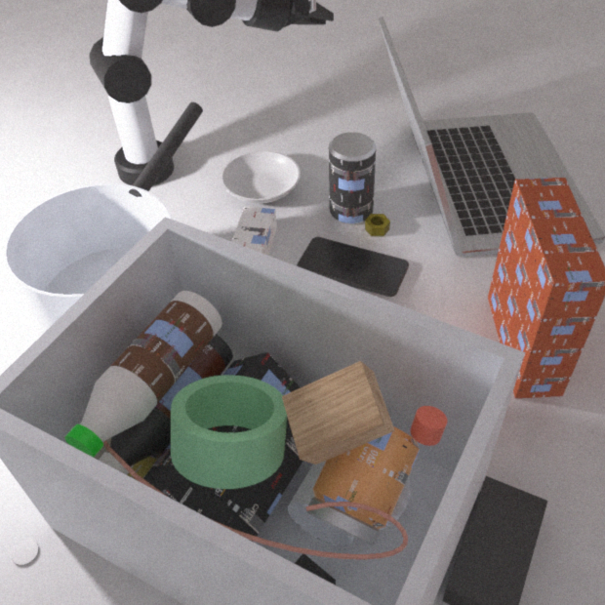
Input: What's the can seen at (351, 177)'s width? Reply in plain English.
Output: The physical width of the can seen at (351, 177) comes out to 2.5 in.
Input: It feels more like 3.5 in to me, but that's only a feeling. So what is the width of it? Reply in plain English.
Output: In reality, the can seen at (351, 177) is 2.5 in wide.
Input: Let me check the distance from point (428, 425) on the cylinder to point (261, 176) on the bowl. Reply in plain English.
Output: The direct distance between point (428, 425) on the cylinder and point (261, 176) on the bowl works out to 24 in.
